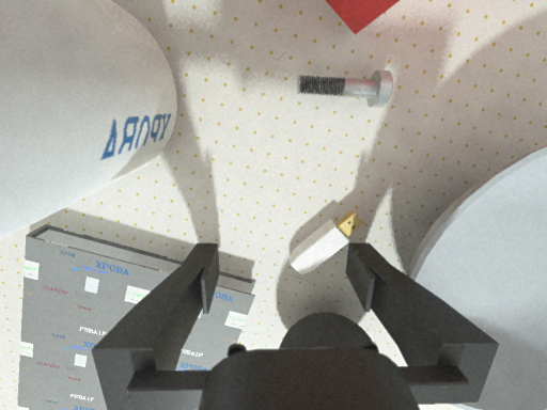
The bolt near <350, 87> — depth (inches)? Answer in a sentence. Relative to the camera, the bolt near <350, 87> sits at a depth of 4.6 inches.
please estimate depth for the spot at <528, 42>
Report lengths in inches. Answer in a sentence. Seen from the camera, the spot at <528, 42> lies at a depth of 4.8 inches.
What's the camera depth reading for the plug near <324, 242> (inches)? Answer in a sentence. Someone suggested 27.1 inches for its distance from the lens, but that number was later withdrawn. The camera is separated from the plug near <324, 242> by 5.6 inches.
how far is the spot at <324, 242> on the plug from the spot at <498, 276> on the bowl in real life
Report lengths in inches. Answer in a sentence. The distance from the spot at <498, 276> on the bowl to the spot at <324, 242> on the plug is 4.4 inches.
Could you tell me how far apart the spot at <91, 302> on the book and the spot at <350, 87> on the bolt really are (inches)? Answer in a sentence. Going straight from the spot at <91, 302> on the book to the spot at <350, 87> on the bolt covers 6.6 inches.
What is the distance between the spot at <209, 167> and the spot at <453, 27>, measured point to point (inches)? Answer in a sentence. The vector from the spot at <209, 167> to the spot at <453, 27> has a length of 5 inches.
